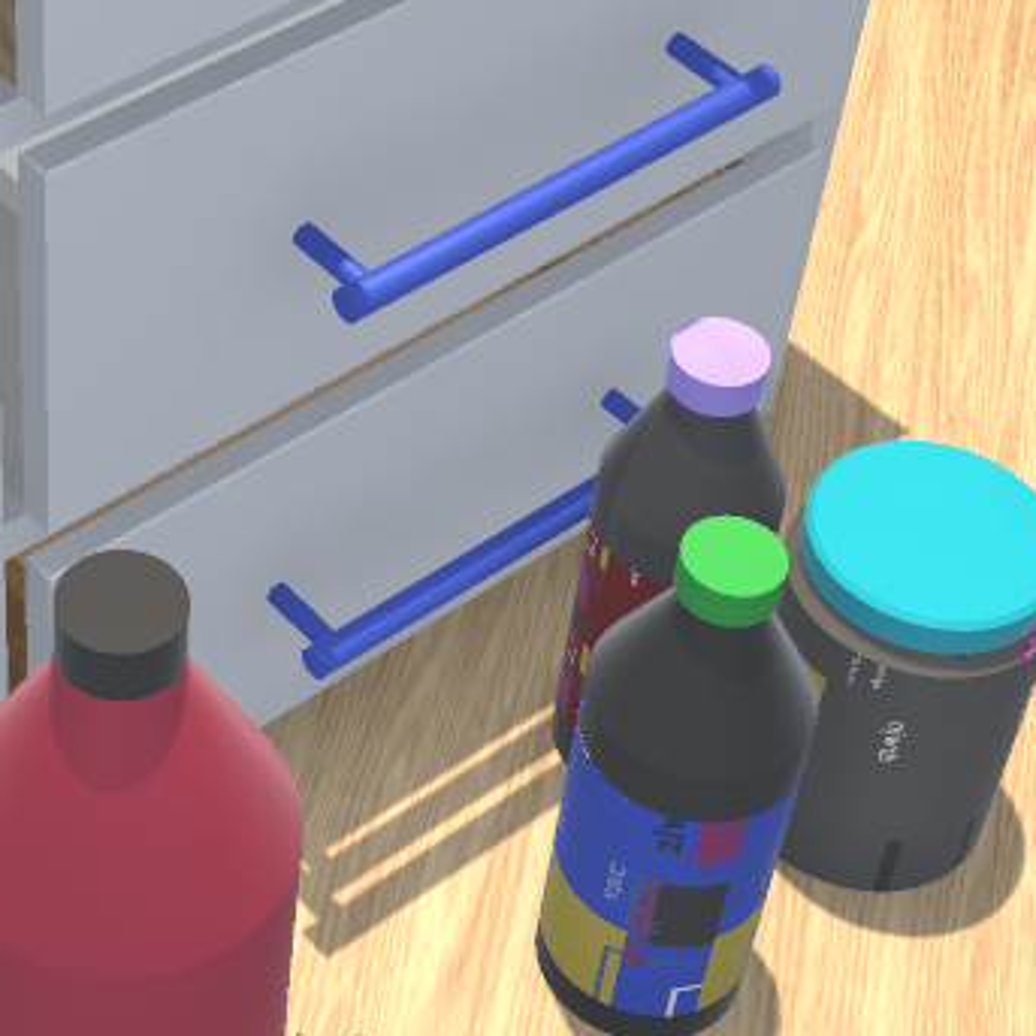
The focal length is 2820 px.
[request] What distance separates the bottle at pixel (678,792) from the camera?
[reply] 31.7 inches.
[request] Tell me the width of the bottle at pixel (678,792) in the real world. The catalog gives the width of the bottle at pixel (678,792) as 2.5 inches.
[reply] 2.5 inches.
